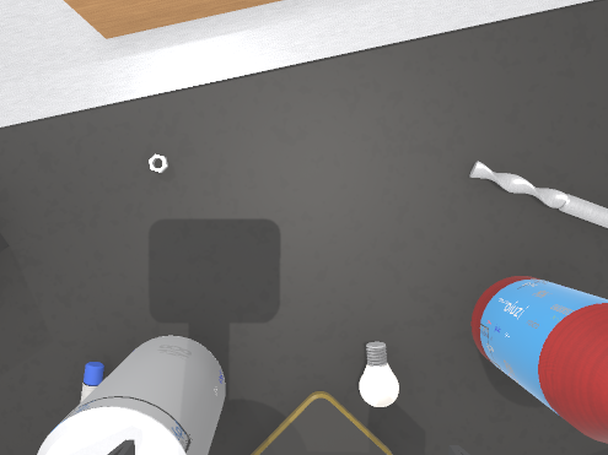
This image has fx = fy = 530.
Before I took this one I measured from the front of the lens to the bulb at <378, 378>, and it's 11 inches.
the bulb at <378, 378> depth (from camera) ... 11 inches.
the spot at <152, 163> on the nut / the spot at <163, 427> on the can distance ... 6 inches.
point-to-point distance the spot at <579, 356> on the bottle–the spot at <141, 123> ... 9 inches.
